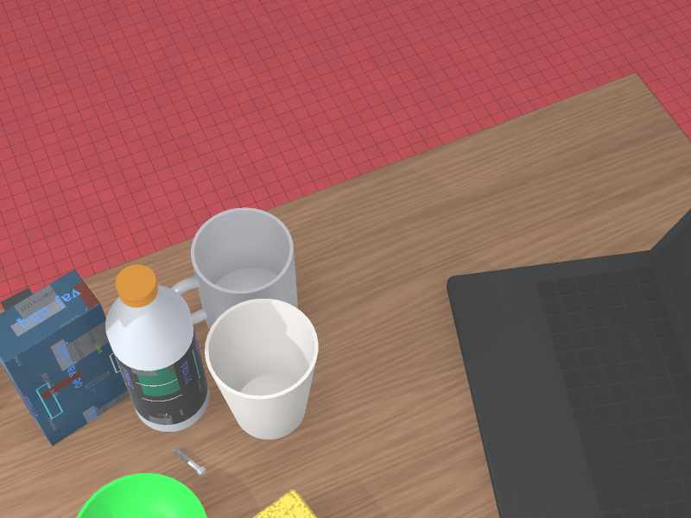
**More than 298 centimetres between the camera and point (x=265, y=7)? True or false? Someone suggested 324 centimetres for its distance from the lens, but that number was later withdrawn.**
false

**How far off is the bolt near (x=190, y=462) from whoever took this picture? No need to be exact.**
approx. 96 centimetres

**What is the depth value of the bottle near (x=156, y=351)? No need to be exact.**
approx. 87 centimetres

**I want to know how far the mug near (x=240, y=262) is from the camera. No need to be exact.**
approx. 106 centimetres

